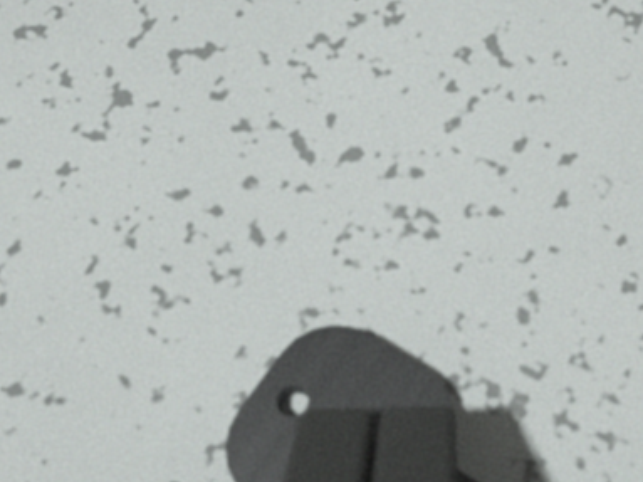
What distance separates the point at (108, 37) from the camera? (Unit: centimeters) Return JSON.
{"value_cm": 16.3}
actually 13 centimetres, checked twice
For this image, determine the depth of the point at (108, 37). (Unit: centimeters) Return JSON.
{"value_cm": 13}
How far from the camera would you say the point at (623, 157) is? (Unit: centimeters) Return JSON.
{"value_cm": 11.4}
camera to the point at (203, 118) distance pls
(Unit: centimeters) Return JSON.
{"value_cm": 12.3}
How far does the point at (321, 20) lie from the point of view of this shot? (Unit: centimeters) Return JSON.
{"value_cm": 12.7}
